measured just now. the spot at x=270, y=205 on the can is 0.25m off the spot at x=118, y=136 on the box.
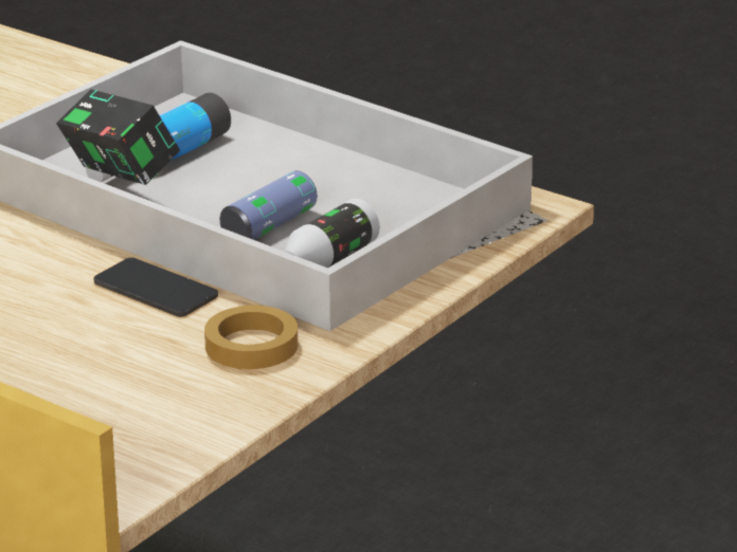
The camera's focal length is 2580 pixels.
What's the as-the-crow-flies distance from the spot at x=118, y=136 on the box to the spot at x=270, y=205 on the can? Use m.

0.25m

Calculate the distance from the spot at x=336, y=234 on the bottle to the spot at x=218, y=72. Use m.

0.62m

